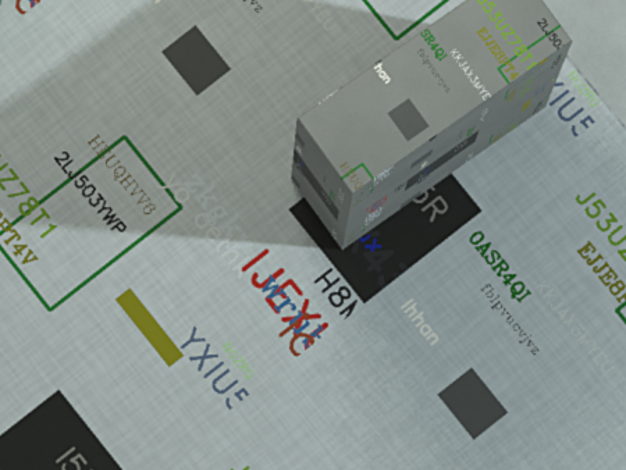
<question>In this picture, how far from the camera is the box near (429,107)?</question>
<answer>about 248 cm</answer>
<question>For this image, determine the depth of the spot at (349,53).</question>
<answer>about 270 cm</answer>
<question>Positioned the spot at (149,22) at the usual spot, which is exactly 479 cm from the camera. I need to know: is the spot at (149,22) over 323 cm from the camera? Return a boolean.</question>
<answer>true</answer>
